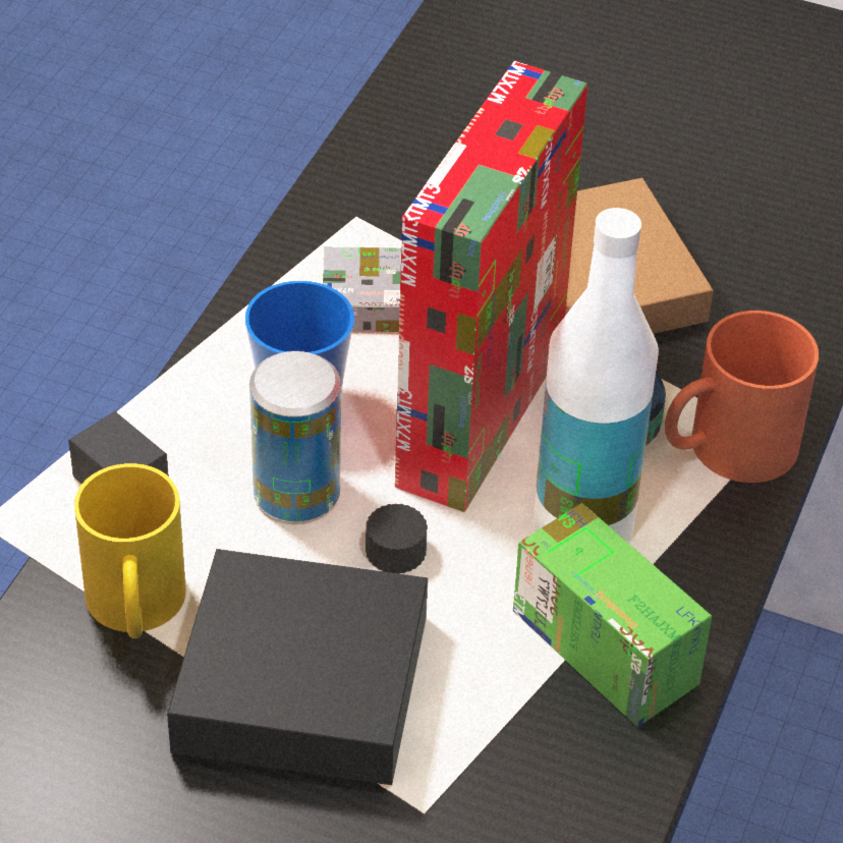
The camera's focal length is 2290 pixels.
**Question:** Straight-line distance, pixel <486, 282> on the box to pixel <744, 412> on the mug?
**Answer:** 0.25 metres

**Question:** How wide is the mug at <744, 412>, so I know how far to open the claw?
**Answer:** 0.09 metres

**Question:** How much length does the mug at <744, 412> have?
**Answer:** 0.13 metres

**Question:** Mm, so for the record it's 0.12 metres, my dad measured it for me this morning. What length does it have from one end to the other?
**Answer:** 0.12 metres

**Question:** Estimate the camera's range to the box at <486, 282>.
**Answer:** 1.45 metres

